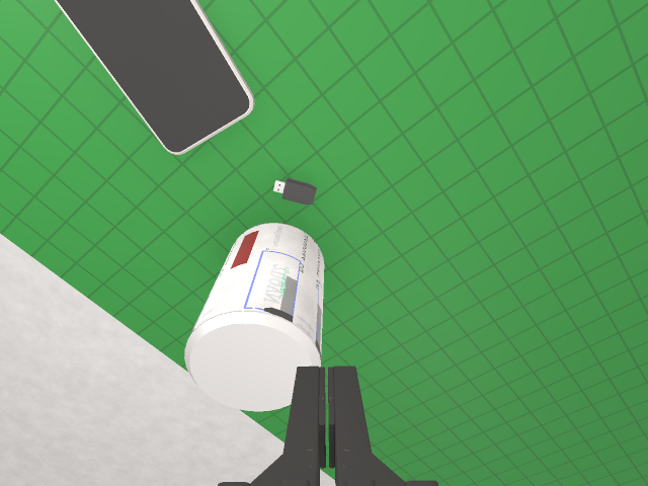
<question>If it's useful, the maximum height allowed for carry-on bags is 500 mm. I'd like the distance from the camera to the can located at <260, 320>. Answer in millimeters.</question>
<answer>Somewhere near 185 mm.</answer>
